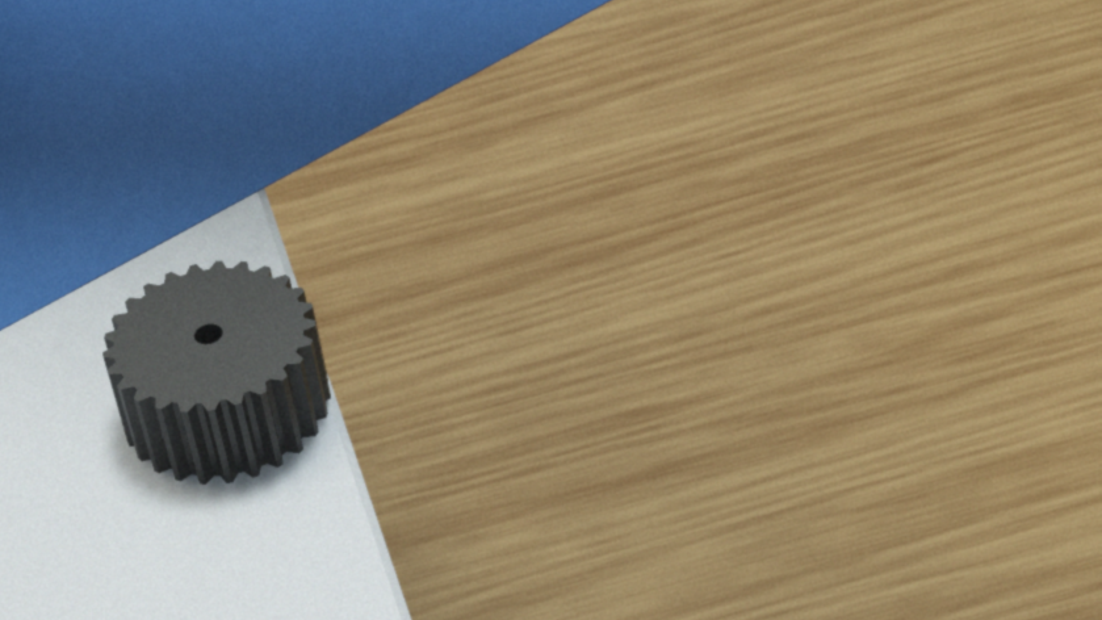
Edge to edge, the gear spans 4 cm.
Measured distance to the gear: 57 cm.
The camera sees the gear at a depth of 57 cm.
